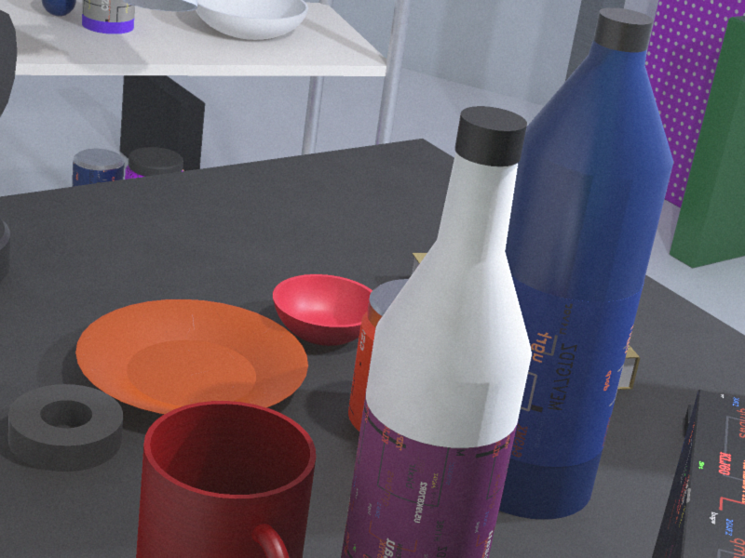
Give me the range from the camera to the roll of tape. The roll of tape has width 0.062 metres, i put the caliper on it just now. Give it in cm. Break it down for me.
Actual size = 6.2 cm (given)
Edges: (8, 427), (122, 427)
Apparent size = 122 - 8 = 114 px
Focal length ≈ 1400 px
Depth = focal length · actual size / apparent size = 1400 · 6.2 / 114 = 76.1 cm
